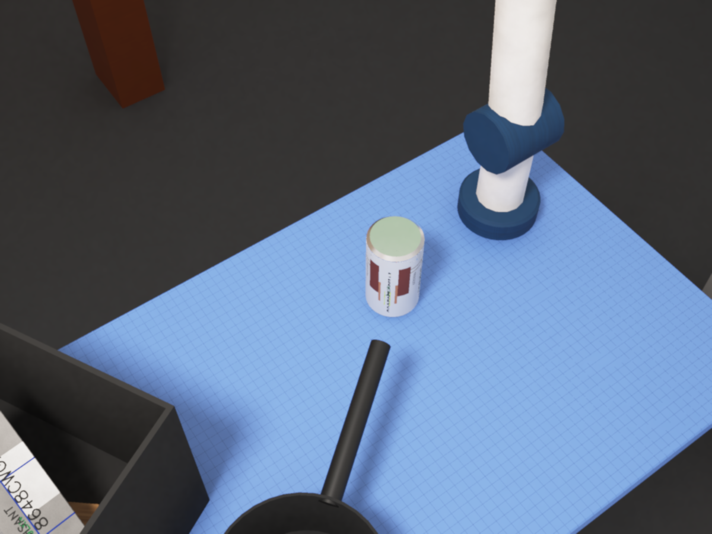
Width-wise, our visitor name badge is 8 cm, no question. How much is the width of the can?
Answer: approximately 6 cm
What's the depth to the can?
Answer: approximately 97 cm
